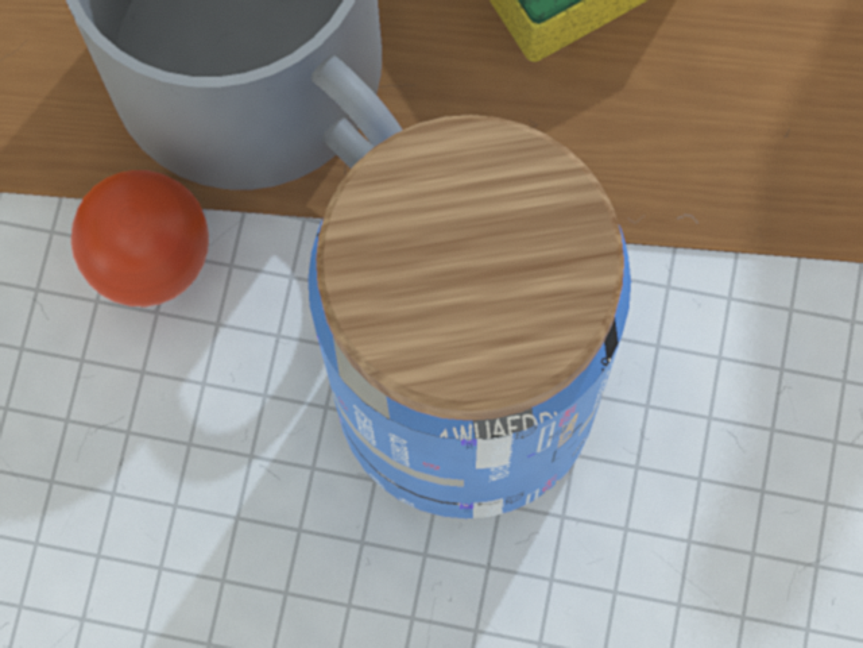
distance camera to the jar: 18 in
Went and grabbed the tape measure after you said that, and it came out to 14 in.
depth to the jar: 14 in
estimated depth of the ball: 17 in
